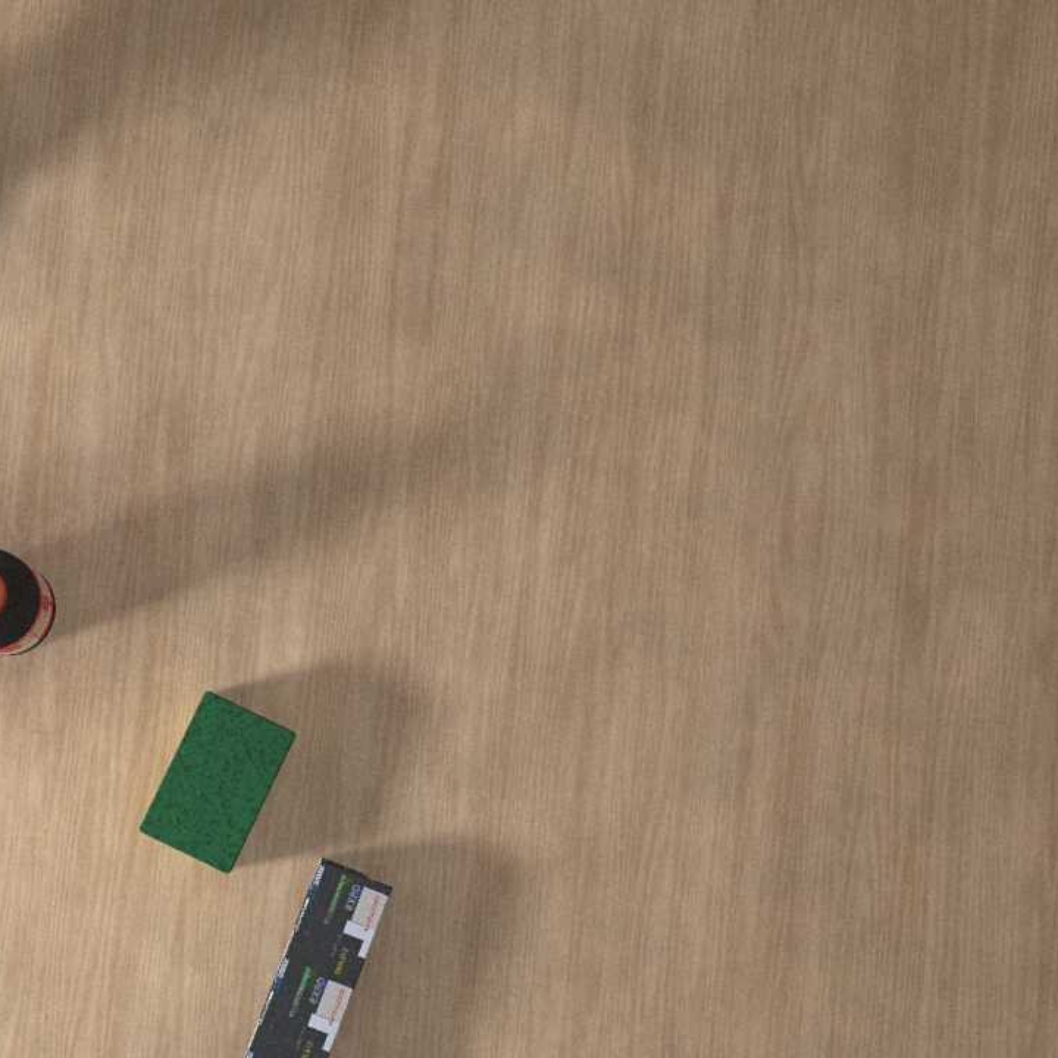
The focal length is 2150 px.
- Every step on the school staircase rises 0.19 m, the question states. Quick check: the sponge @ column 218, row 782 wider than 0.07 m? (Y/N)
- N
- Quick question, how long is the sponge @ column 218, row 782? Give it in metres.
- around 0.09 m
